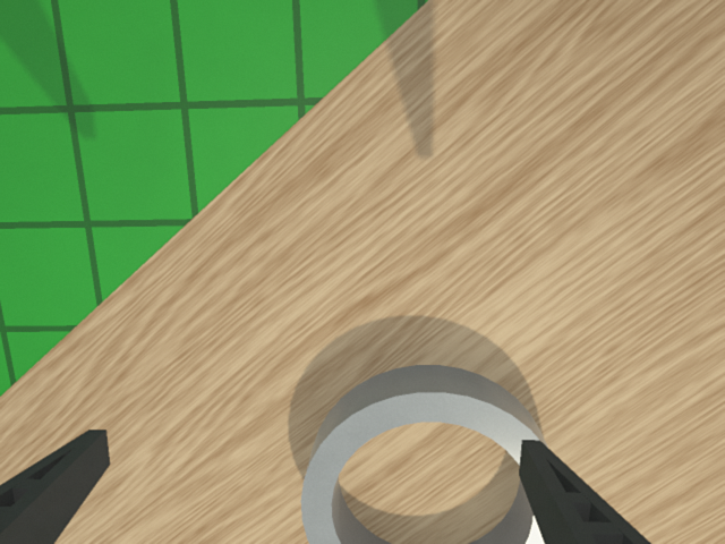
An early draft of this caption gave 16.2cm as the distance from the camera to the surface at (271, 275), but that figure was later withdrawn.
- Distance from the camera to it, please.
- 21.7cm from the camera.
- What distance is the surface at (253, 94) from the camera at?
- About 20.1cm from the camera.
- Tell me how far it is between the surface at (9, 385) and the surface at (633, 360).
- That's roughly 25.6cm.
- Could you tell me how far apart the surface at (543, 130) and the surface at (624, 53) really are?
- Just about 3.6cm.
